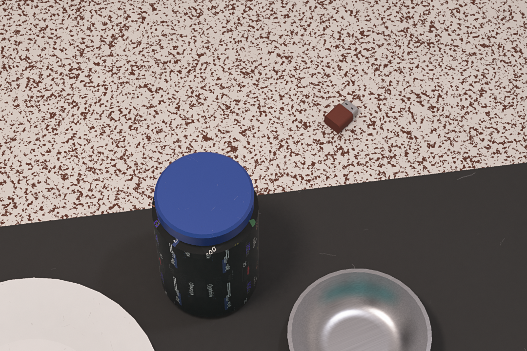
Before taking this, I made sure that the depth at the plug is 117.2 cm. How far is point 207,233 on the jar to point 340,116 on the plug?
Straight line: 23.5 cm.
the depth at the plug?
Based on your figure, 117.2 cm.
